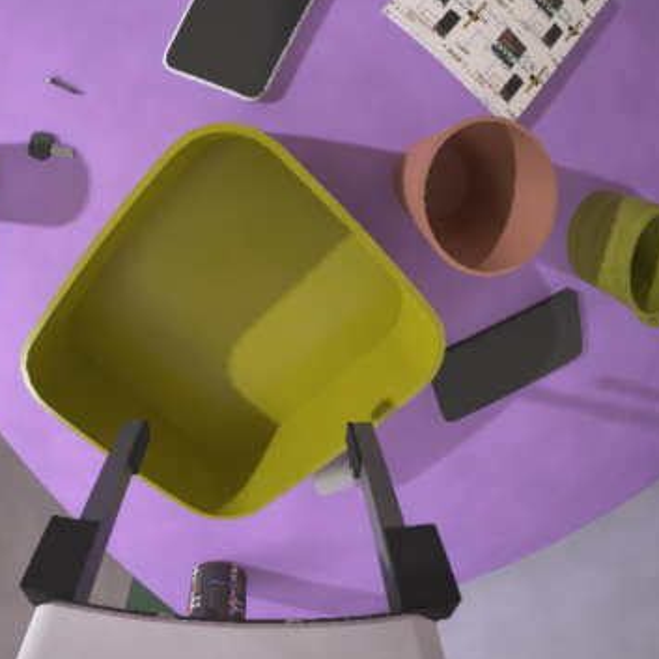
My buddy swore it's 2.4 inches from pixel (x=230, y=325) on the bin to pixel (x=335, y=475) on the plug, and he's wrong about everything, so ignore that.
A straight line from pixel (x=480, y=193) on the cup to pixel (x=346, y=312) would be 5.2 inches long.
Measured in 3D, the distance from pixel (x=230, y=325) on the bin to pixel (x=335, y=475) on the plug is 6.2 inches.
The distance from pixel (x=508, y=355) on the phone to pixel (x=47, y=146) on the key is 15.7 inches.
